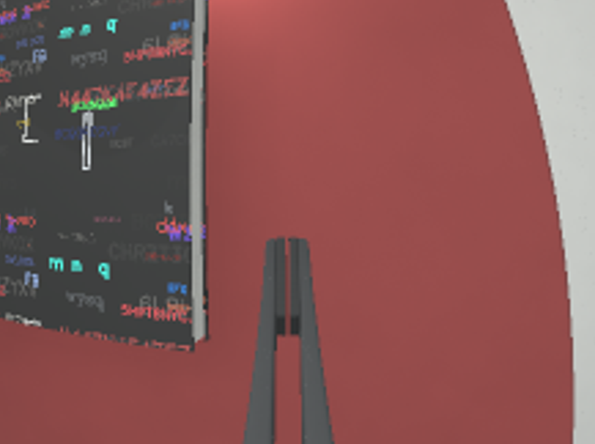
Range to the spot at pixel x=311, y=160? ~6.4 in
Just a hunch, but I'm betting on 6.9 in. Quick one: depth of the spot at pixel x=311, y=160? ~6.4 in
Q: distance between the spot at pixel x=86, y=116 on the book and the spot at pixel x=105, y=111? ~0.4 in
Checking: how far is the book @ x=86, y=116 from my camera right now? ~6.3 in
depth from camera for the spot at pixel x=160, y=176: ~6.1 in
